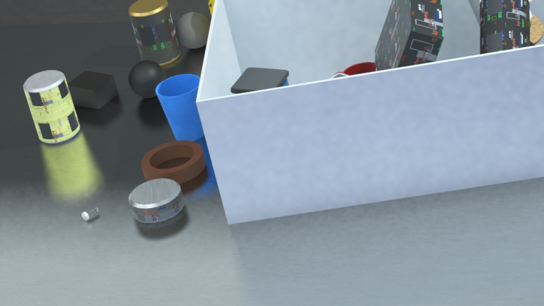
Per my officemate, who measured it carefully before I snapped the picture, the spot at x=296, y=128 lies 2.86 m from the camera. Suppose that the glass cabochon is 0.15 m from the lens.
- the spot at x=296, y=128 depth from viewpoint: 2.86 m
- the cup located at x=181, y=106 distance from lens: 3.17 m
